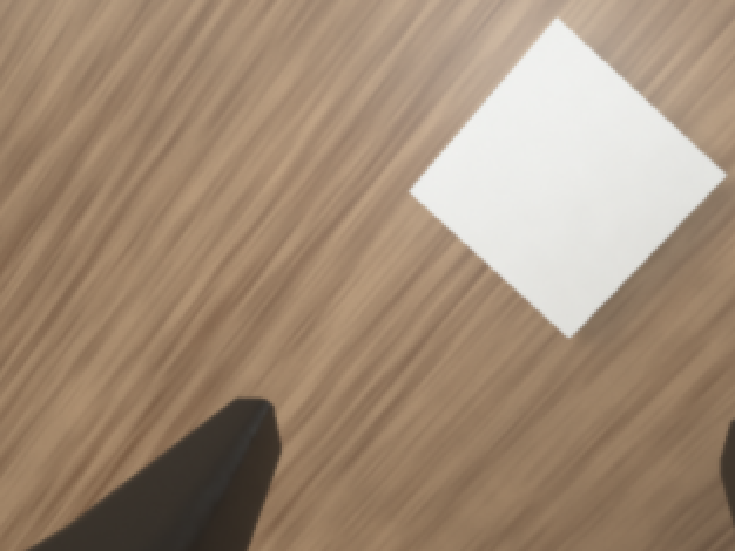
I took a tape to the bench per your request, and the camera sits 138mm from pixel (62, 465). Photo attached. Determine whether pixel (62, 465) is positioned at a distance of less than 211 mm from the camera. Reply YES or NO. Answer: YES
